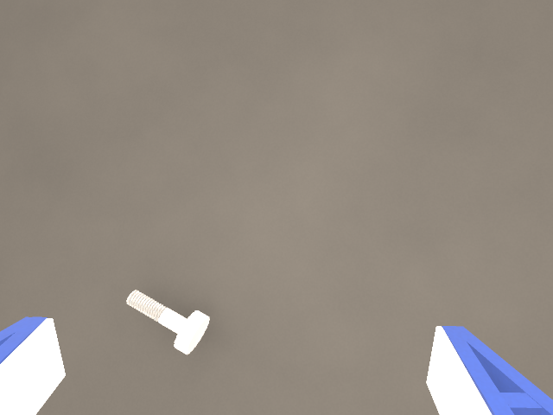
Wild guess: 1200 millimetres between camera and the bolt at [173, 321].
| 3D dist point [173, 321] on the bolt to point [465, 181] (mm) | 117 |
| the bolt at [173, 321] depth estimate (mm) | 136 |
